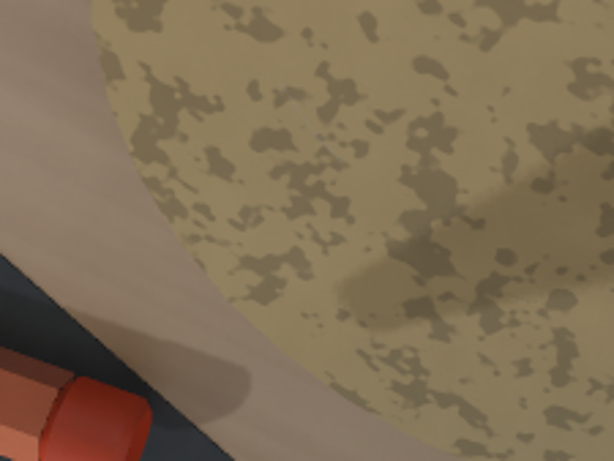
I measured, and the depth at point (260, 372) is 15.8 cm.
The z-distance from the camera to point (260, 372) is 15.8 cm.
